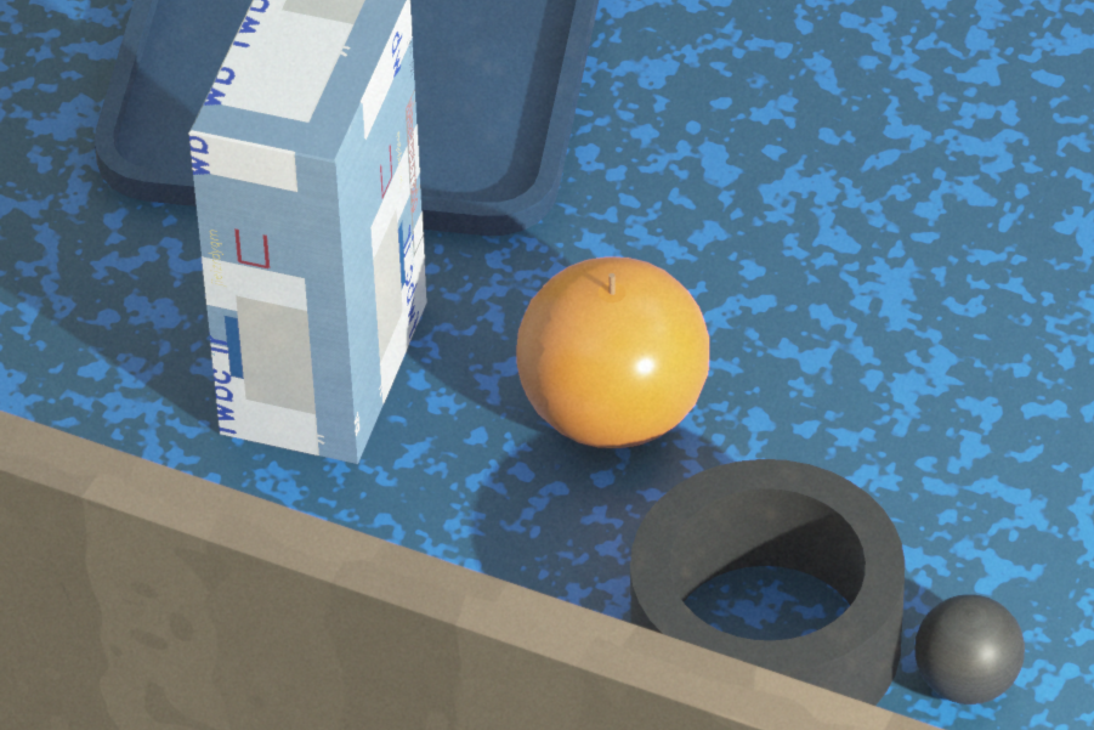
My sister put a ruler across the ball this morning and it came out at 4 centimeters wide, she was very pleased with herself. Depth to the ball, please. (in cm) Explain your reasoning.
Physical span = 4.0 cm (from the question)
Endpoints: (914, 649), (1024, 649)
Span in the image = 1024 - 914 = 110 px
Focal length ≈ 5120 px
Distance = focal length × physical span / span in the image = 5120 × 4.0 / 110 = 186.2 cm
